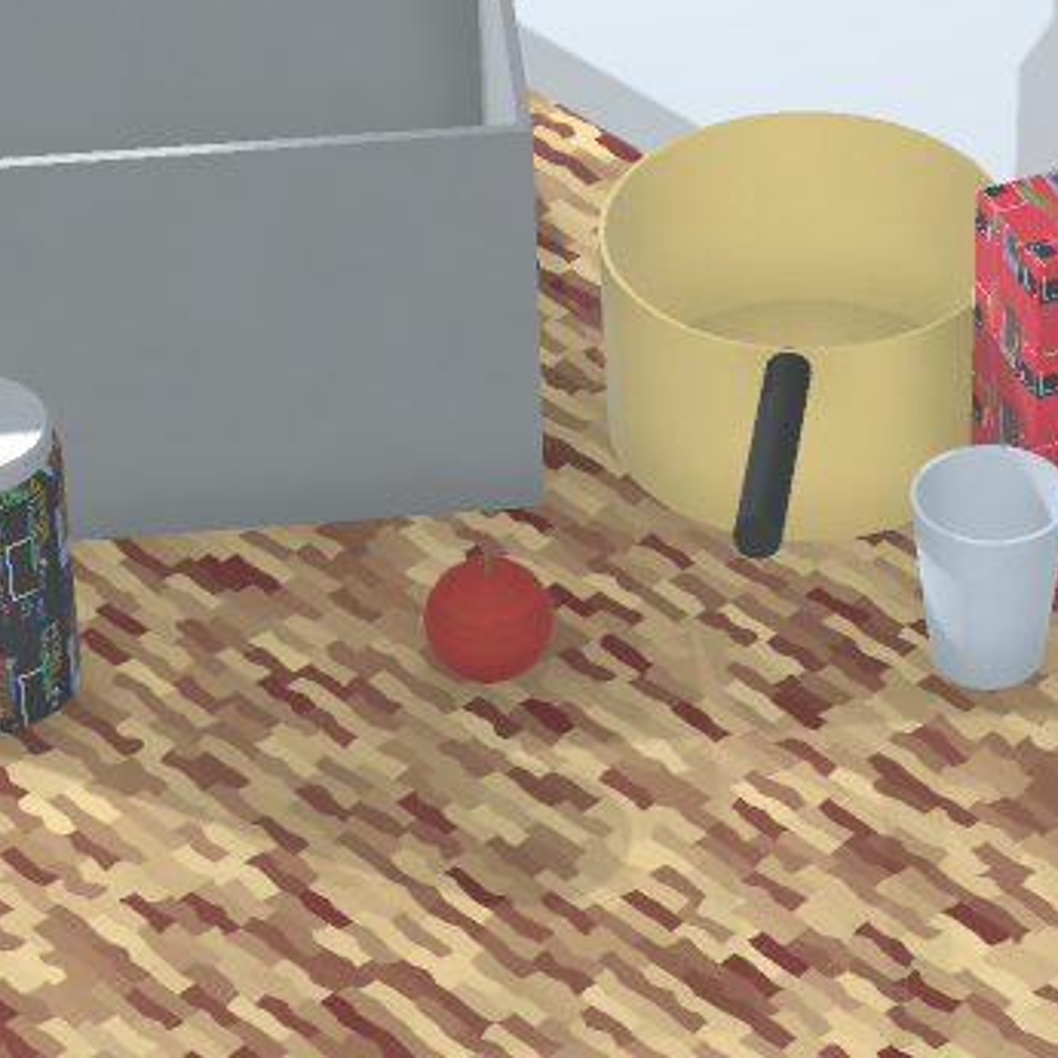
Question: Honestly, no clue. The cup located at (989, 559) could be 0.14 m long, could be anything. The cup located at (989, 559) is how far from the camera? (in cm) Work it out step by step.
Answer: Real size ≈ 11.2 cm
Edges: (992, 446), (992, 688)
Apparent size = 688 − 446 = 242 px
Focal length ≈ 5760 px
Depth = focal length × real size / apparent size = 5760 × 11.2 / 242 = 266.6 cm
